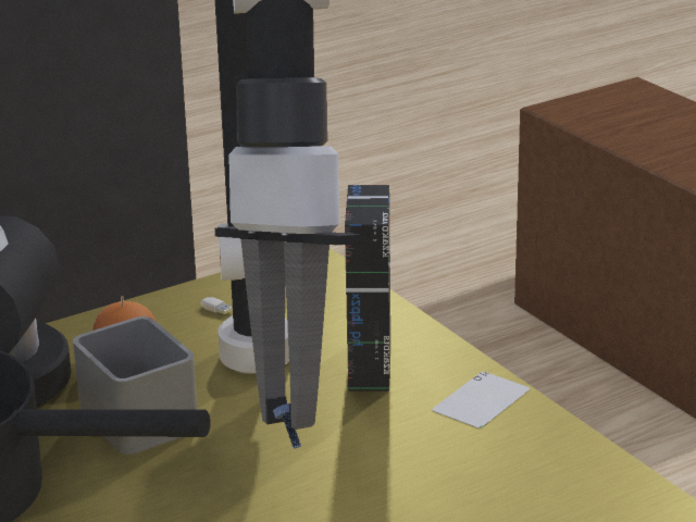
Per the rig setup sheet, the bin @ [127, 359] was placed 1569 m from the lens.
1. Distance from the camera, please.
That 1569 m doesn't fit this picture. I'd estimate 1569 millimetres.
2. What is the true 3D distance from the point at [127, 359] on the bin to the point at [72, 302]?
582 millimetres
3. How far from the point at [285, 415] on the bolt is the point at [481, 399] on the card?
503 millimetres
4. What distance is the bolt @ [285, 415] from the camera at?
1086 millimetres
